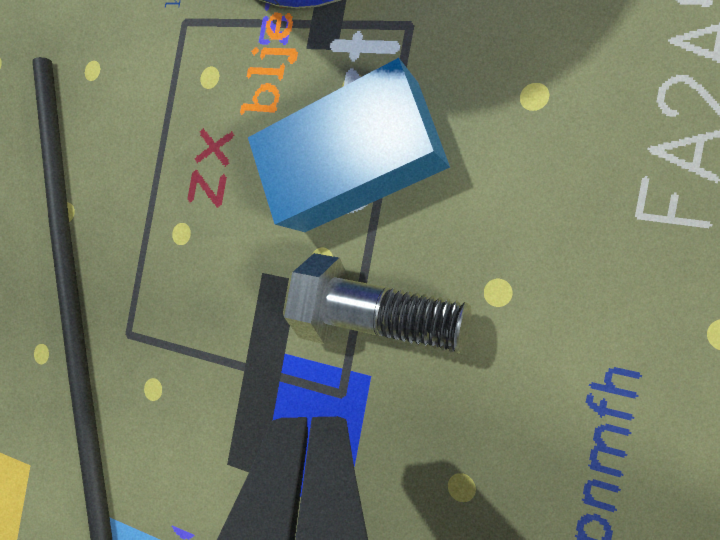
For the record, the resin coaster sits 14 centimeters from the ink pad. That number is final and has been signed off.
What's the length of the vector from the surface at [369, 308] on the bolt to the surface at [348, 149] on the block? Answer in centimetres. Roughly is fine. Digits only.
4
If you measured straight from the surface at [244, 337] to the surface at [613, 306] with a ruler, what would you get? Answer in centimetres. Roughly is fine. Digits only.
10
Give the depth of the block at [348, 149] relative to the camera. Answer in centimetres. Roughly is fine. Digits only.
14
